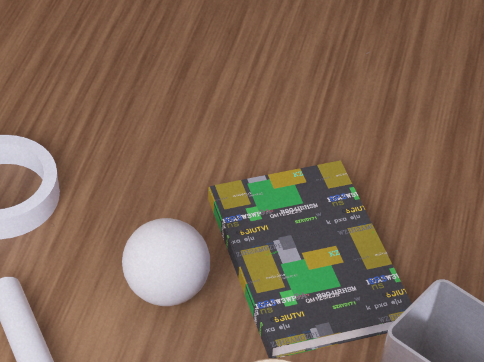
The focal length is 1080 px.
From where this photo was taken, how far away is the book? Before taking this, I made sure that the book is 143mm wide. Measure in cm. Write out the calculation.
Real size ≈ 14.3 cm, as given
Edge pixels: (240, 281), (375, 230)
Apparent size = √((375 − 240)² + (281 − 230)²) = 144 px
Depth = focal length × real size ÷ apparent size = 1080 × 14.3 ÷ 144 = 107.2 cm
